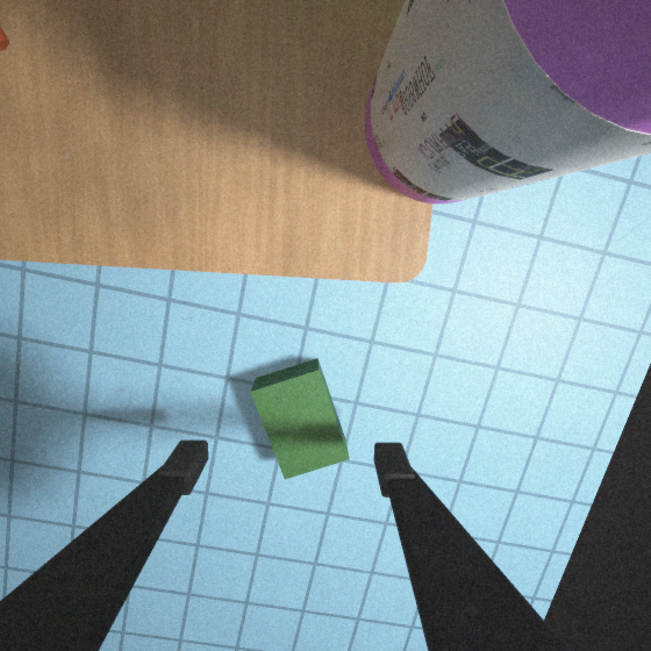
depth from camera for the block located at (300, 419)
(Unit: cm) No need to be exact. 15 cm
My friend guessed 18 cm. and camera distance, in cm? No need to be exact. 15 cm
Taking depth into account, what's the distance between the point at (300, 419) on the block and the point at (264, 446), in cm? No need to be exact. 3 cm
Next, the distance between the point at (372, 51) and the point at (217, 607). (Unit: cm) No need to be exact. 25 cm
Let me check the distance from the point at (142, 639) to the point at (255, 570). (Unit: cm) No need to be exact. 7 cm
